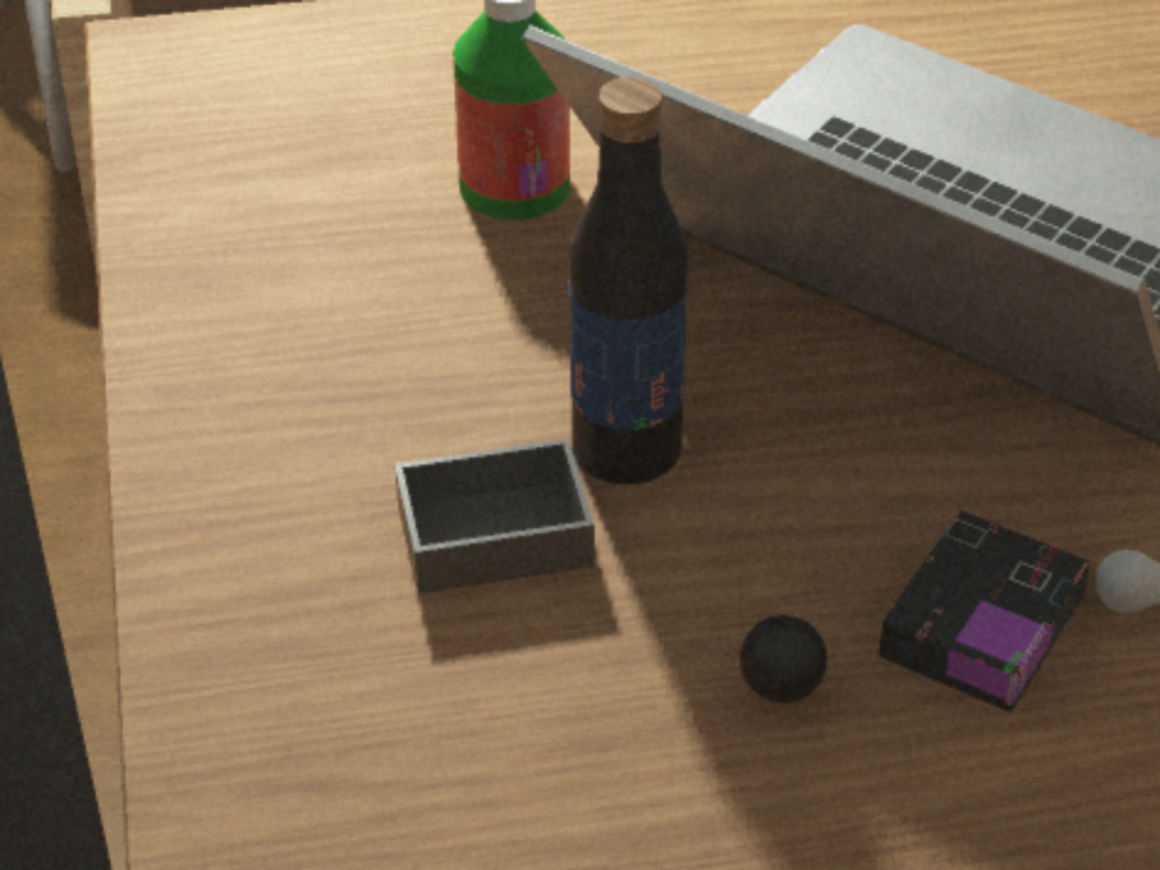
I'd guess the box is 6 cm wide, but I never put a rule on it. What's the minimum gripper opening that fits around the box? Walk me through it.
Distance from the camera ≈ 124.3 cm
Endpoints: (912, 578), (1054, 638)
Apparent span = sqrt((1054 - 912)^2 + (638 - 578)^2) = 154 px
Focal length ≈ 2520 px
Real span = distance from the camera * apparent span / focal length = 124.3 * 154 / 2520 = 7.6 cm
